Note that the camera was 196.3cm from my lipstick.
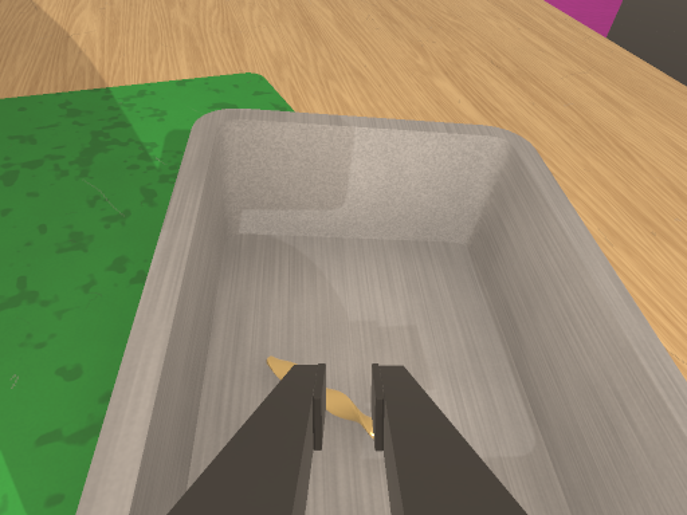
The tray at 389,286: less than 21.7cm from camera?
yes

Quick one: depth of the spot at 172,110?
25.5cm

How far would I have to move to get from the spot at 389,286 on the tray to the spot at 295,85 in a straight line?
16.8cm

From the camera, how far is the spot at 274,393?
10.7cm

